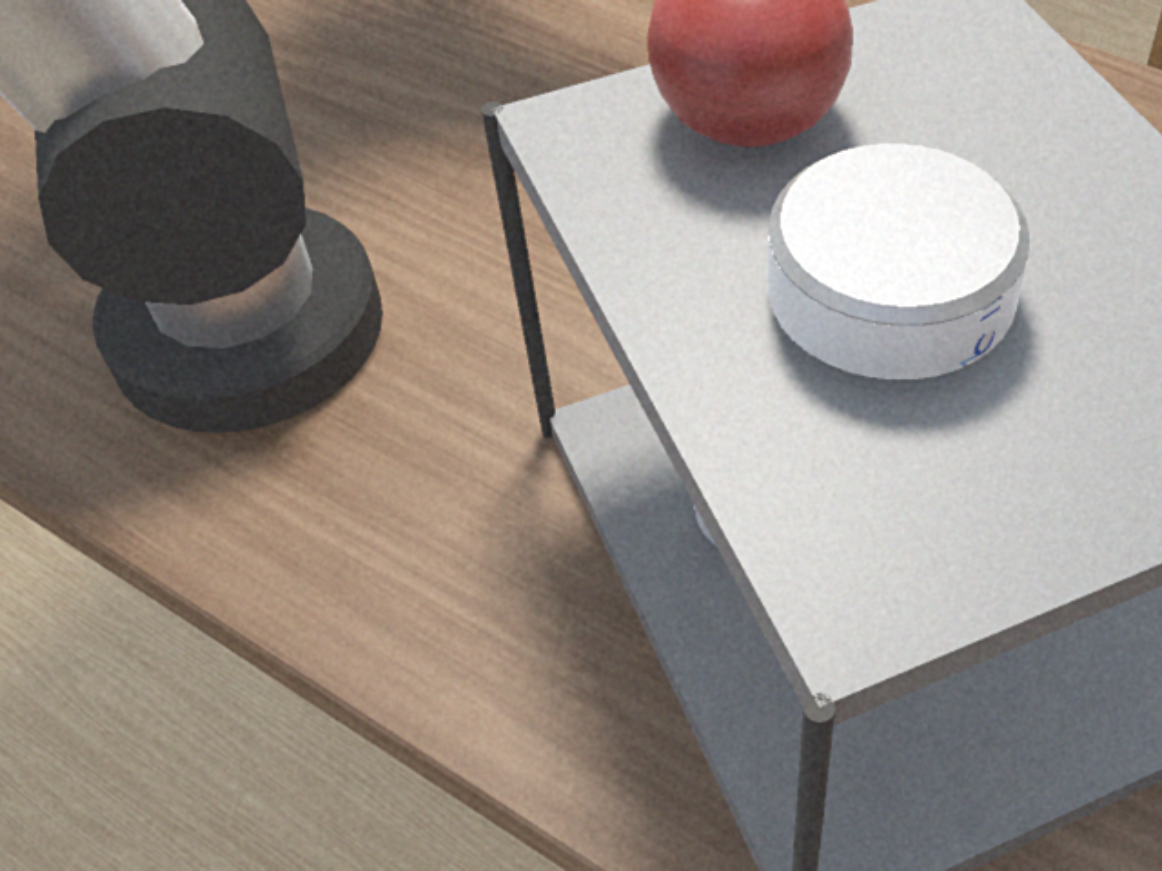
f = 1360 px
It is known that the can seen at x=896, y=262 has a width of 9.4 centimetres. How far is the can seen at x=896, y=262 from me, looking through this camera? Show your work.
Actual span = 9.4 cm (your figure)
Edge pixels: (768, 262), (1026, 262)
Span in pixels = 1026 - 768 = 258 px
Distance = focal length * actual span / span in pixels = 1360 * 9.4 / 258 = 49.6 cm
